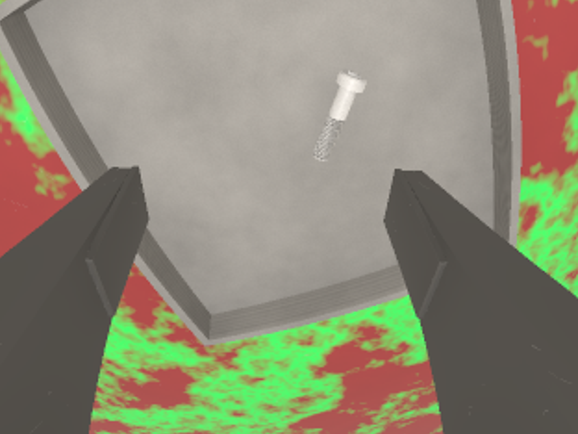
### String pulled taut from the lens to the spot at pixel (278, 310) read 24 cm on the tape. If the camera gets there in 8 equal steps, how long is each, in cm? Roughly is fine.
That would be 3 cm.

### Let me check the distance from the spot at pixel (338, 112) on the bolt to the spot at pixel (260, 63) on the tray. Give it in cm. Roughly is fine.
A string stretched from the spot at pixel (338, 112) on the bolt to the spot at pixel (260, 63) on the tray would measure 4 cm.

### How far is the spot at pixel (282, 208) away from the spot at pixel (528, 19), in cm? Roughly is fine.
The spot at pixel (282, 208) and the spot at pixel (528, 19) are 16 cm apart.

